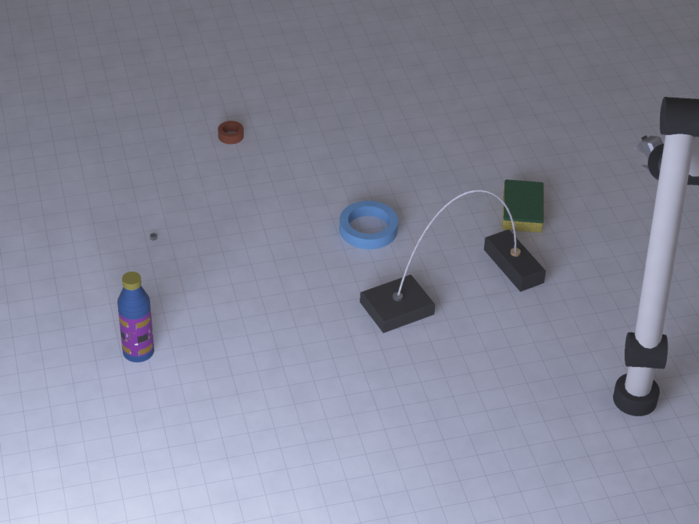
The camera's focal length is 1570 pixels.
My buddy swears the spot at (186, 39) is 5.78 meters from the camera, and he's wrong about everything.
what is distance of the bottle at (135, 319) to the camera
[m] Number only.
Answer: 2.55
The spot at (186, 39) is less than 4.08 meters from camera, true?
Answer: Yes.
